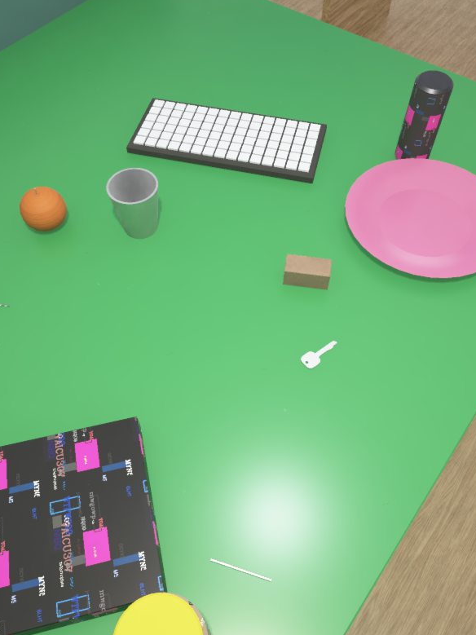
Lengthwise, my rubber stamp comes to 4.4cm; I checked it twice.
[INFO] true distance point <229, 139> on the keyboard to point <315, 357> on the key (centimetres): 40.8
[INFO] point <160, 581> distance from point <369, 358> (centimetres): 35.7
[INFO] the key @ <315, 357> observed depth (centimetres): 70.5
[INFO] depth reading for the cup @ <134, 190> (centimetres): 81.3
